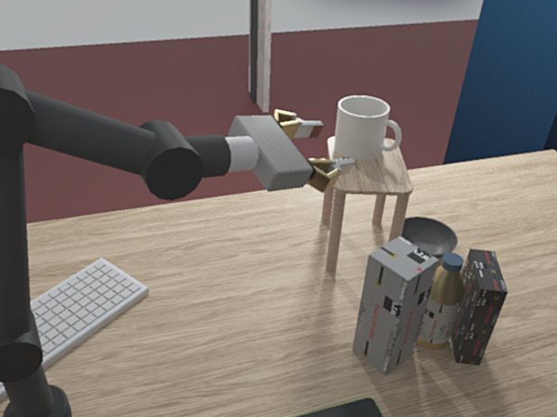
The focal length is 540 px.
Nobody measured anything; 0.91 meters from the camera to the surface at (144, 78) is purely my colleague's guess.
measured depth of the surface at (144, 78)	4.21 meters
